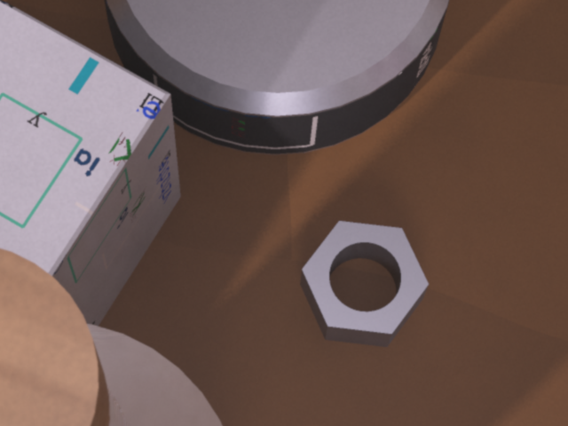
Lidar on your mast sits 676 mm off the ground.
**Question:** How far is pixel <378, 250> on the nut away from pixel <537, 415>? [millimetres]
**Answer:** roughly 53 mm

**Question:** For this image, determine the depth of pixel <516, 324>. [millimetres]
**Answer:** Close to 420 mm.

